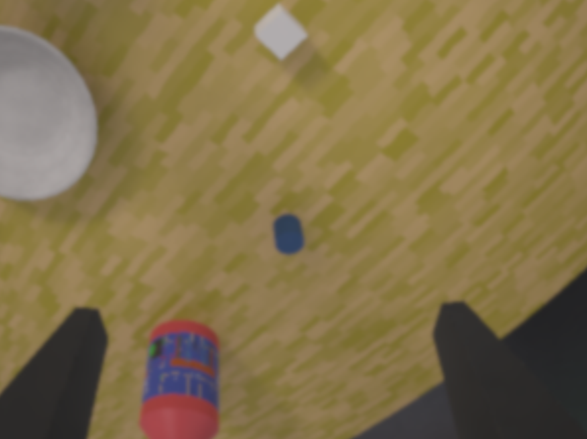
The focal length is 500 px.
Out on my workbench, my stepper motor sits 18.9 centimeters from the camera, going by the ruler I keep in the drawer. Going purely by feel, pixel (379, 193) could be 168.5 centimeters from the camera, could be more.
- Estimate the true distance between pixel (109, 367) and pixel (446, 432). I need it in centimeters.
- 232.5 centimeters.
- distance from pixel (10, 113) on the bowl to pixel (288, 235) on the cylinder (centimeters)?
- 22.3 centimeters.
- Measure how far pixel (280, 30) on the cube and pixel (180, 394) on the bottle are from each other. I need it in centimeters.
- 29.1 centimeters.
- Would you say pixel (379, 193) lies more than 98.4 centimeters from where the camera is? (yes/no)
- No.
